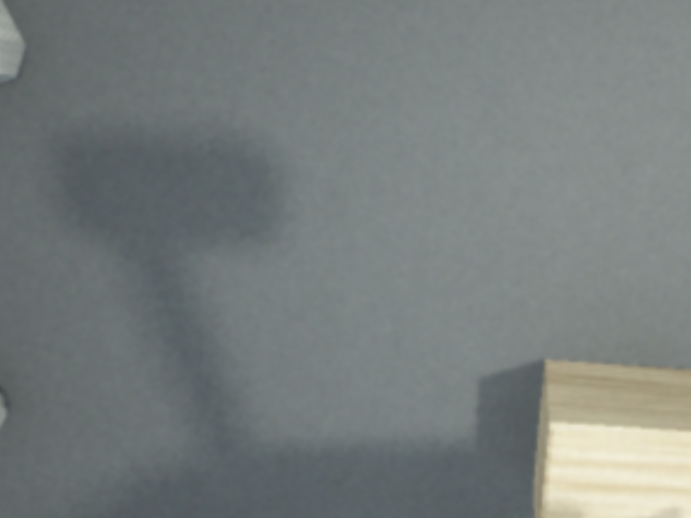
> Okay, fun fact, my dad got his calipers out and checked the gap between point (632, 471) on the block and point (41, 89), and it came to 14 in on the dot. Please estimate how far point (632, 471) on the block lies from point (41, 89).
14 in
